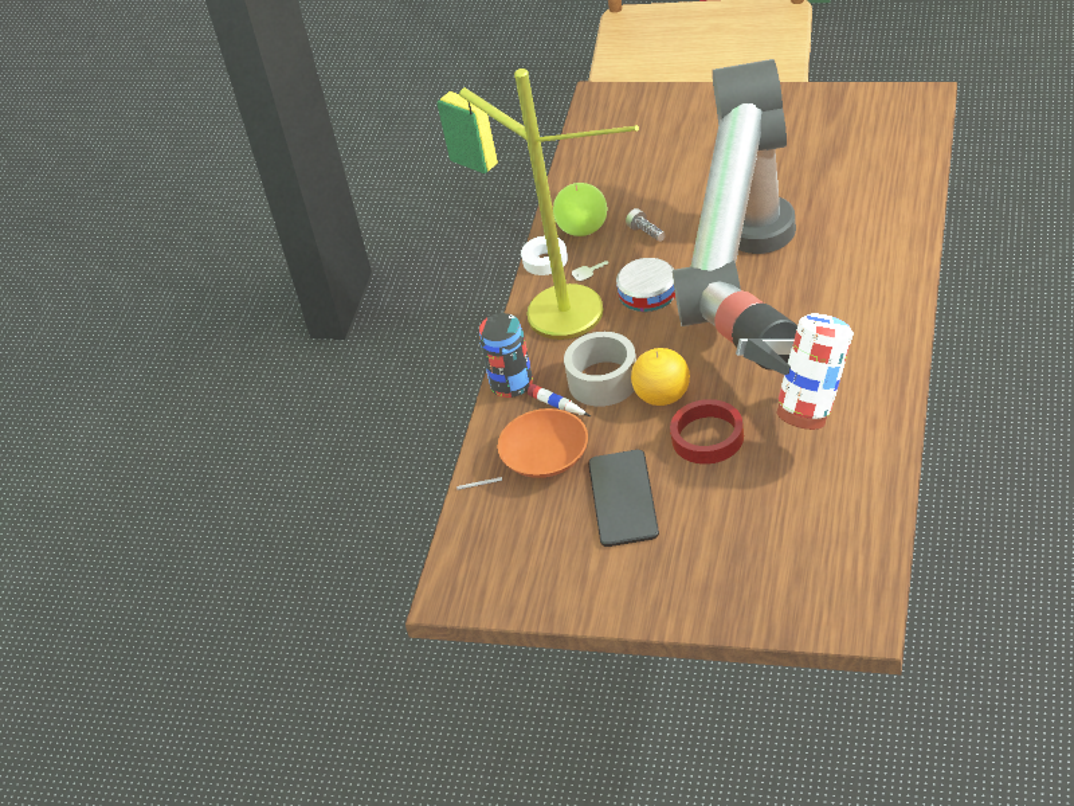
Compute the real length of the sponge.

0.4 feet

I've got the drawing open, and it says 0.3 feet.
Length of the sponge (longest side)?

0.3 feet

